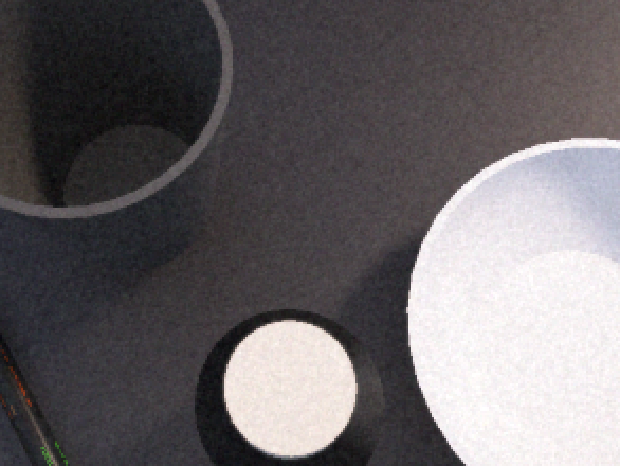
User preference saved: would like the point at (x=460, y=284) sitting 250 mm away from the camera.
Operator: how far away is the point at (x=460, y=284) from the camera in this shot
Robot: approx. 304 mm
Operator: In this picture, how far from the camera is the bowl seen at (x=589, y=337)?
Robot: approx. 309 mm
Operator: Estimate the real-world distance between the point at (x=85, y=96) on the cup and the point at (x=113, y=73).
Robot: approx. 15 mm
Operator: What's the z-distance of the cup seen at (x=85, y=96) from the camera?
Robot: approx. 302 mm
